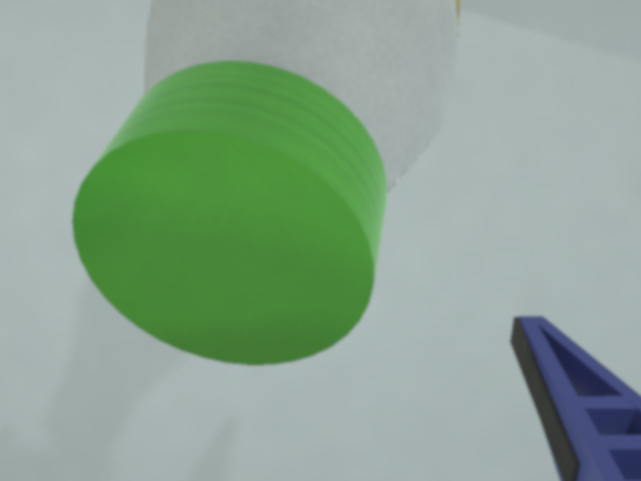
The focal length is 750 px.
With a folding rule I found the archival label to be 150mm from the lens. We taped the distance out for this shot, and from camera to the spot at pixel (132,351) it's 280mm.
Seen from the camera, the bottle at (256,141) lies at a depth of 60mm.
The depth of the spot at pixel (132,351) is 280mm.
